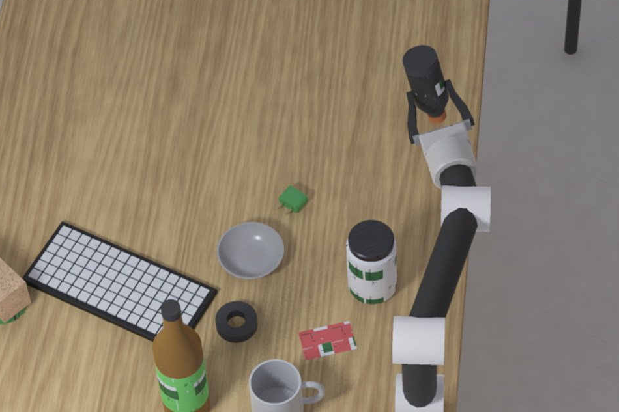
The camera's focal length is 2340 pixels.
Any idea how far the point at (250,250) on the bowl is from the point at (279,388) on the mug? 27 cm
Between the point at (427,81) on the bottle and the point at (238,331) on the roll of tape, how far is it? 52 cm
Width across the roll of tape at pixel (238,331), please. 7 cm
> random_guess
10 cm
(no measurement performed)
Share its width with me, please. 7 cm
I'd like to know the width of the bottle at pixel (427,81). 5 cm
